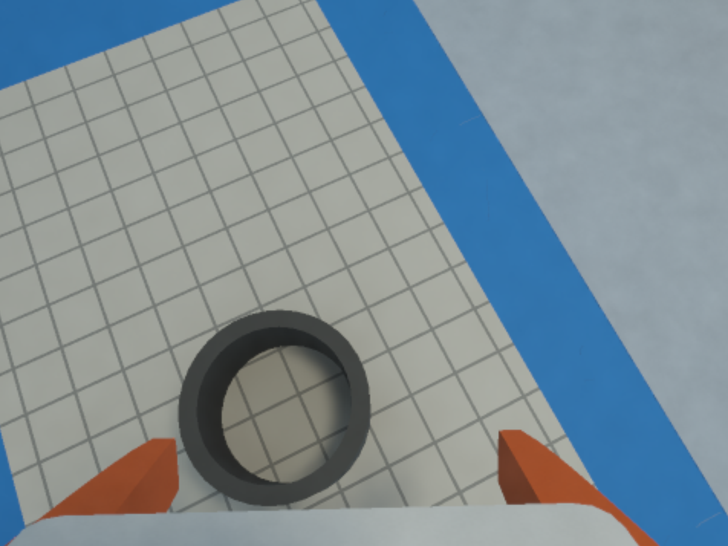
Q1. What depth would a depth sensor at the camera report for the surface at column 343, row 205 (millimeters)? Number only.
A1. 366

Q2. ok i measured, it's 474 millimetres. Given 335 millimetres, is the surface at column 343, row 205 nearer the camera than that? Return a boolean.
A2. false

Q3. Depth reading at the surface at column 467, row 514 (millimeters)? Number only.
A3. 137

